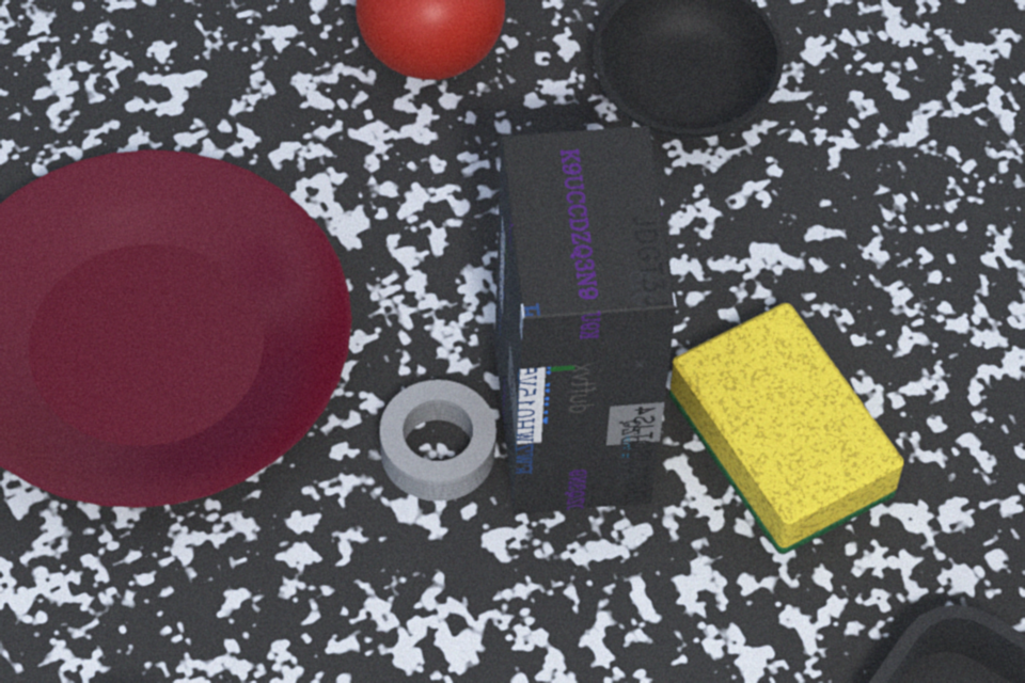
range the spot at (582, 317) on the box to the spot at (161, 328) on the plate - 0.3 m
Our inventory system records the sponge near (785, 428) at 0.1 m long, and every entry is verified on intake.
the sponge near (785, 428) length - 0.1 m
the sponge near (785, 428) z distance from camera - 1.4 m
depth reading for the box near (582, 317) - 1.2 m
